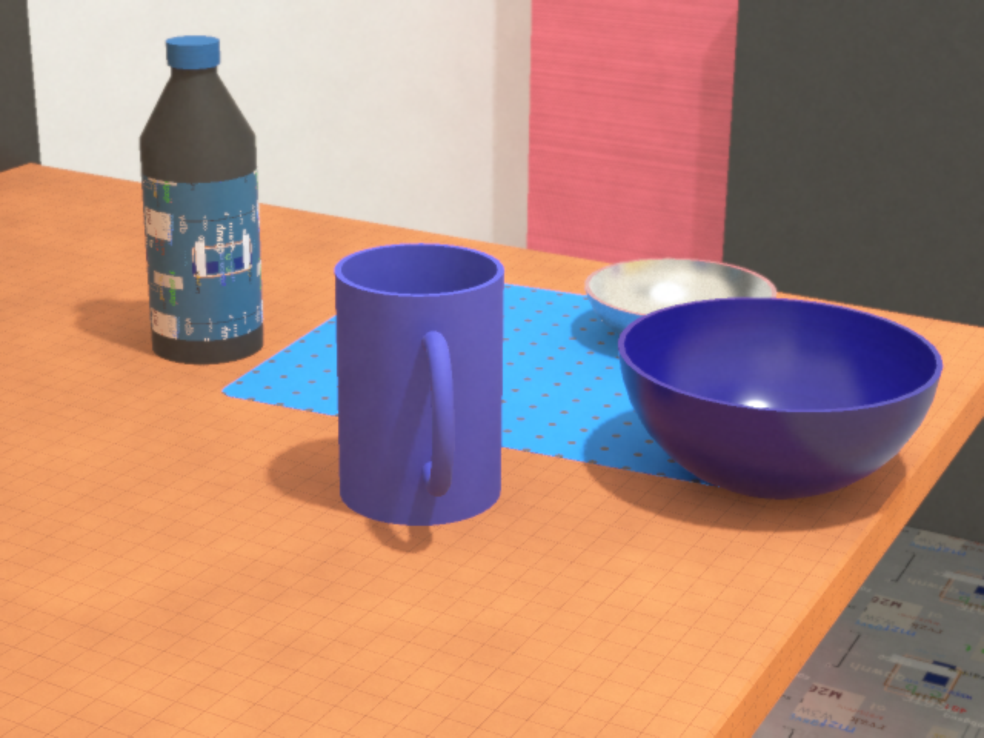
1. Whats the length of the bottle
187 mm.
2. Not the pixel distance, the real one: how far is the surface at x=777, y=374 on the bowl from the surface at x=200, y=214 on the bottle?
331 mm.
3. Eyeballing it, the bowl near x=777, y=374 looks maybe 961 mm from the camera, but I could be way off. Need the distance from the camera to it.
931 mm.
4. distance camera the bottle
977 mm.
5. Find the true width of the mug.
77 mm.
